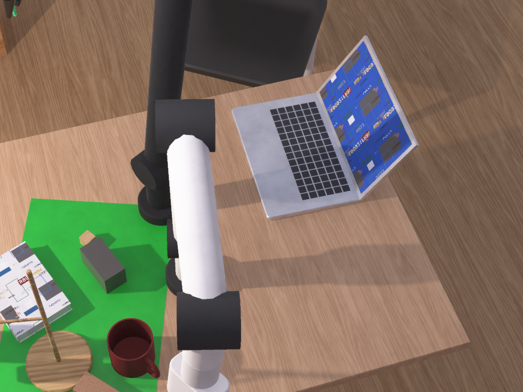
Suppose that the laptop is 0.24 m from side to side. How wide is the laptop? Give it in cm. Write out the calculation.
True size = 24.0 cm (as stated)
Answer: 24.0 cm
